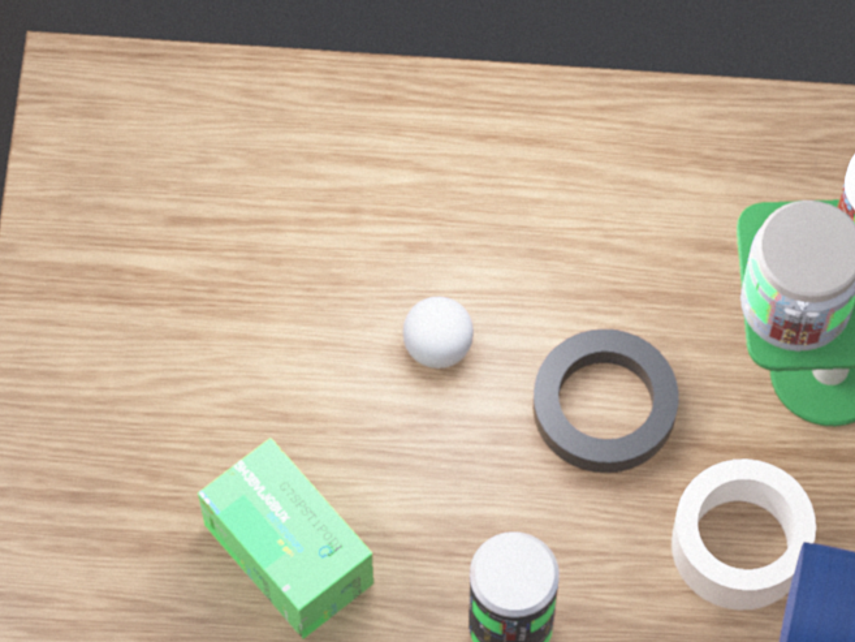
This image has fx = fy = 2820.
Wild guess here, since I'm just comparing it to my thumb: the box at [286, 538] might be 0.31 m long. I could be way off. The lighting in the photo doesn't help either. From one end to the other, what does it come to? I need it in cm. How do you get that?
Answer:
Depth ≈ 217.0 cm
Edges: (228, 470), (346, 606)
Size in the image = √((346 − 228)² + (606 − 470)²) = 180 px
Real size = depth × size in the image ÷ focal length = 217.0 × 180 ÷ 2820 = 13.9 cm
